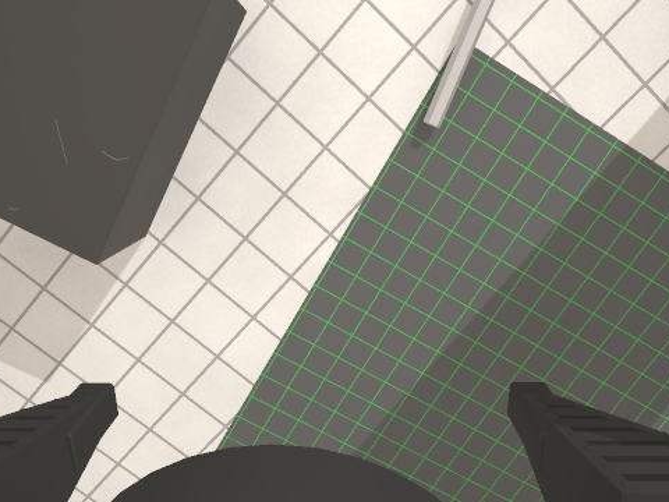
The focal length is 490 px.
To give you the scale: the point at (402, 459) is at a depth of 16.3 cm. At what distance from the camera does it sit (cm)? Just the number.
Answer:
16.3
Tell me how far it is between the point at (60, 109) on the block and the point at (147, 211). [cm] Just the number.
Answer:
3.4
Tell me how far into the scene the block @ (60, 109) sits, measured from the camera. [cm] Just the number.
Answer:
10.7
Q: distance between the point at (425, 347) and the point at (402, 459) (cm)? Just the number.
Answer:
4.1
